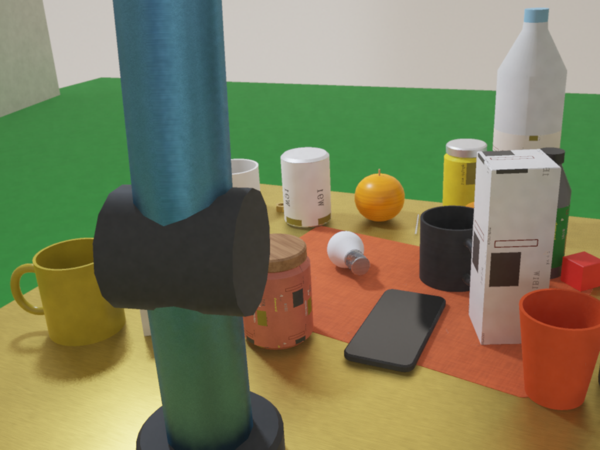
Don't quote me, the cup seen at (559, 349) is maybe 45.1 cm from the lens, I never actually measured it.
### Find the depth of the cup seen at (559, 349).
About 56.6 cm

